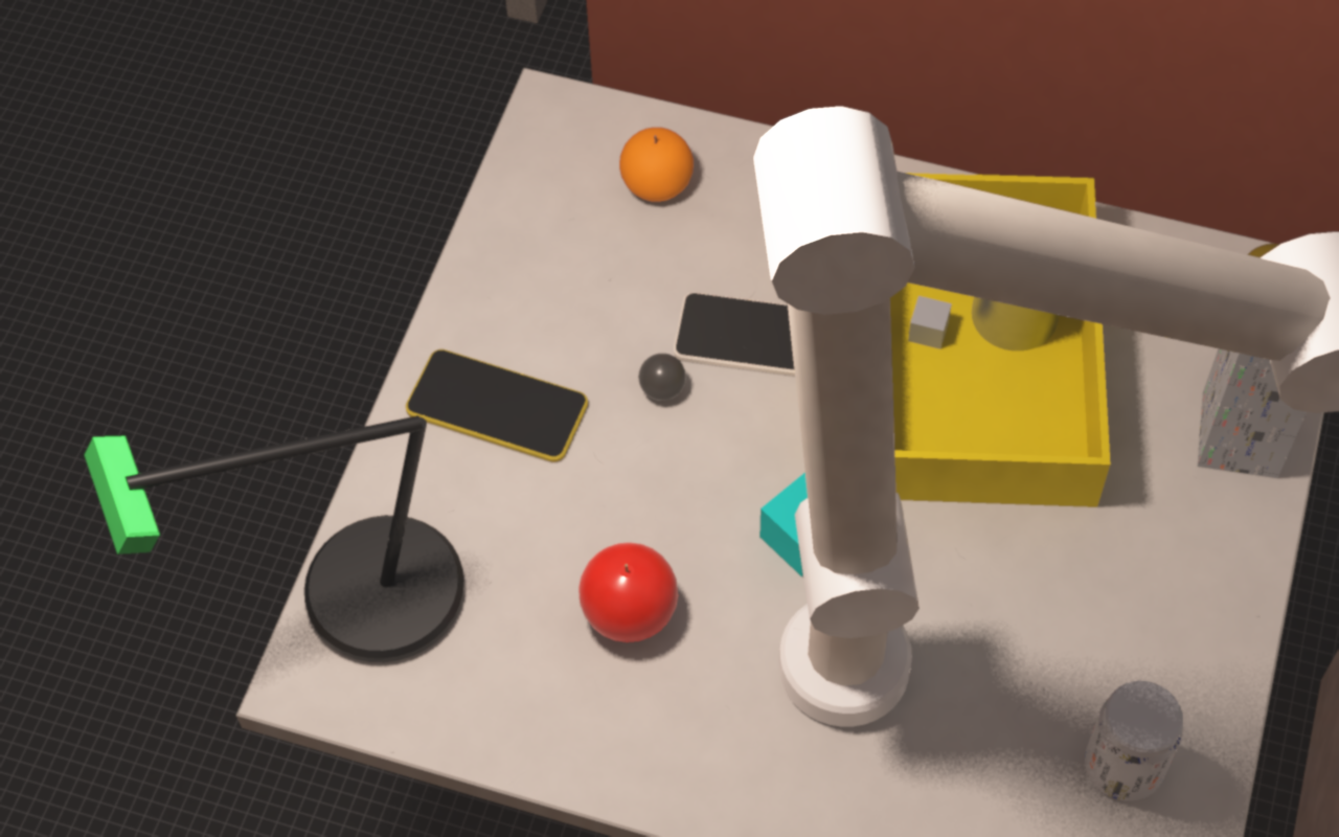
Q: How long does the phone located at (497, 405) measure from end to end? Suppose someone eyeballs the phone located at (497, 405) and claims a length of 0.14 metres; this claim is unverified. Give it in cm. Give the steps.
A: Distance from the camera ≈ 199.1 cm
Edges: (418, 380), (575, 430)
Size in the image = √((575 − 418)² + (430 − 380)²) = 165 px
Focal length ≈ 2230 px
Real size = distance from the camera × size in the image / focal length = 199.1 × 165 / 2230 = 14.7 cm
